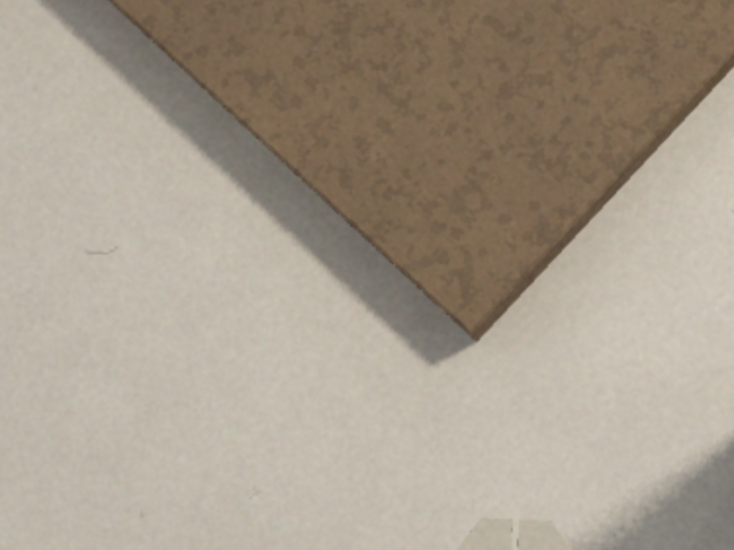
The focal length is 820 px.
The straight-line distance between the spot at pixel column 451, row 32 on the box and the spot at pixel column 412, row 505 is 120 mm.
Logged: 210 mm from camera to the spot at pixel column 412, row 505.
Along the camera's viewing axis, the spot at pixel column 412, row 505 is 210 mm out.
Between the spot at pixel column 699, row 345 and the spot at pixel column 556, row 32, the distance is 86 mm.
